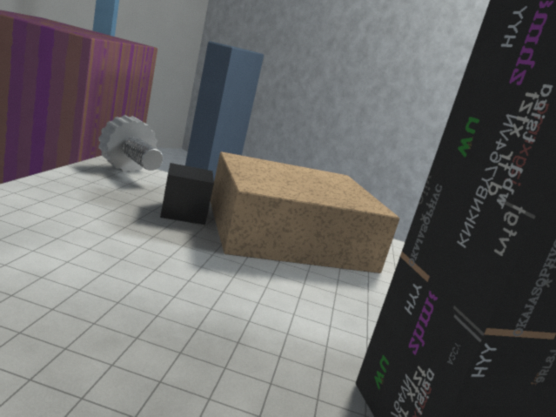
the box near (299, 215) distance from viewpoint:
31.4 cm
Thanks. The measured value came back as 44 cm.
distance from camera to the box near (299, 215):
44 cm
